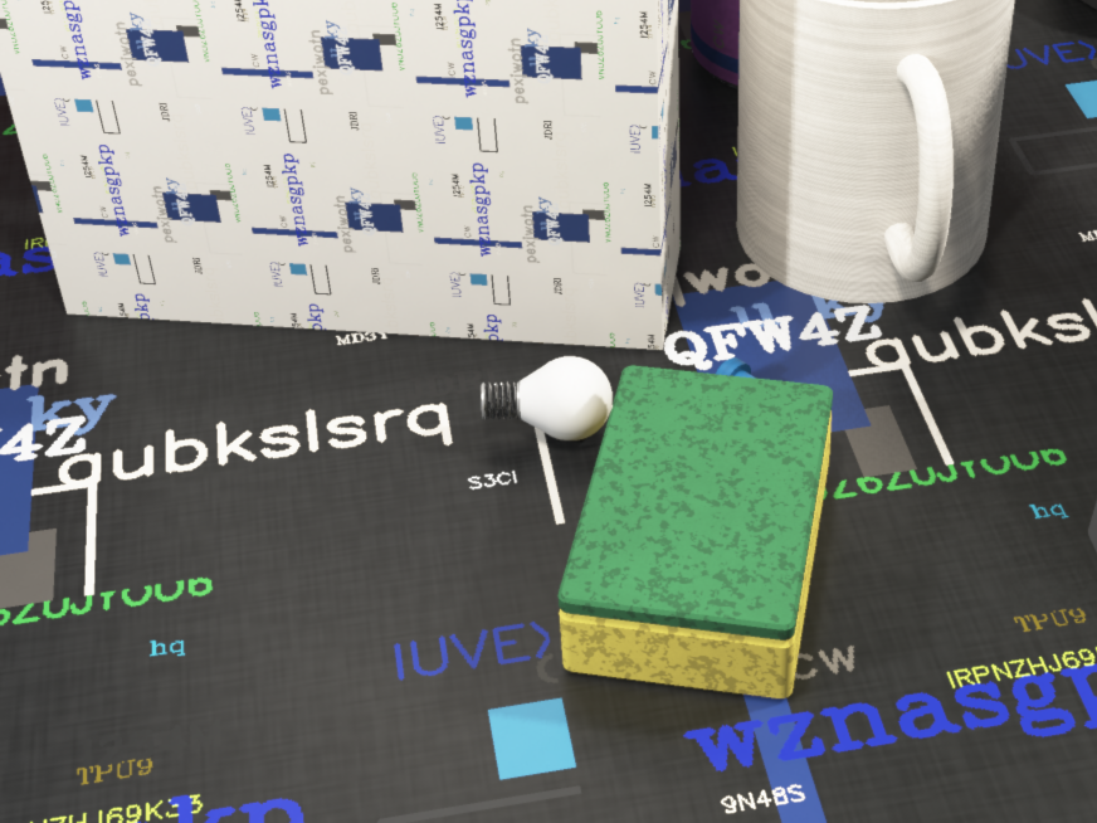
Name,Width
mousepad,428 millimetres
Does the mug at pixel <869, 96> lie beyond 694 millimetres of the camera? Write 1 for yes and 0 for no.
0
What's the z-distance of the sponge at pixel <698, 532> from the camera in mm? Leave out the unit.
533
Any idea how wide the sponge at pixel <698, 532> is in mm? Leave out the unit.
65
